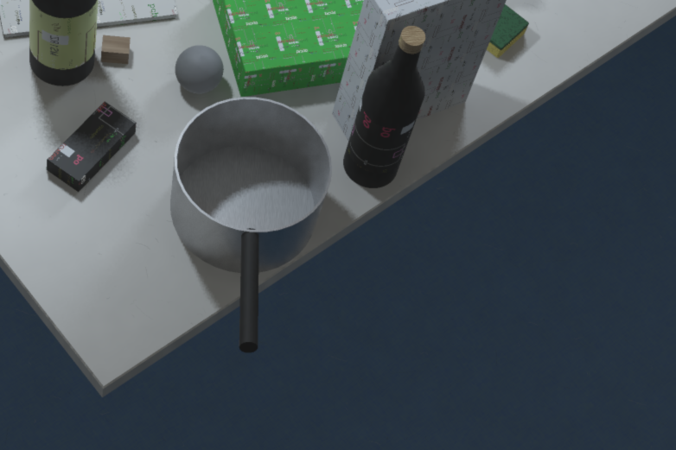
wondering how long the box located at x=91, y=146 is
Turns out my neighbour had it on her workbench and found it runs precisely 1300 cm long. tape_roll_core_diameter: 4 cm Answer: That 1300 cm doesn't fit this picture. I'd estimate 12 cm.
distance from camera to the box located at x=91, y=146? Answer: Estimated at 213 cm.
